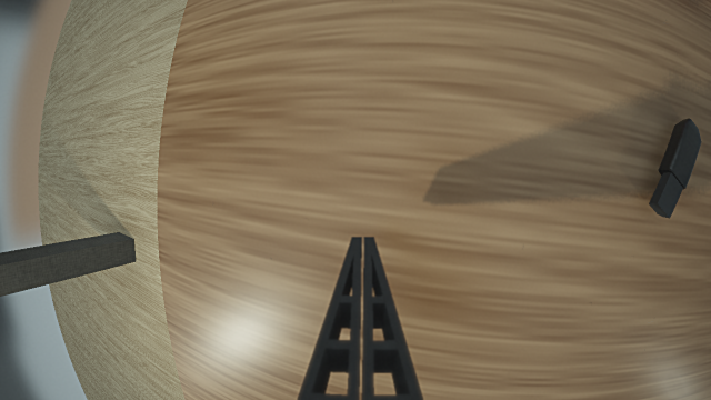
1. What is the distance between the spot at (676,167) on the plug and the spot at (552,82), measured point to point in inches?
approximately 2.9 inches
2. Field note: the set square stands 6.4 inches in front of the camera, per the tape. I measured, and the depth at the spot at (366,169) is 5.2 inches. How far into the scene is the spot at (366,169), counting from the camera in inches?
5.2 inches
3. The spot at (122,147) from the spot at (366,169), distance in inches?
approximately 69 inches
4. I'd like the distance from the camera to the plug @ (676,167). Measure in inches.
approximately 2.9 inches
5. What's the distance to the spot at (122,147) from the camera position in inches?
approximately 49.6 inches
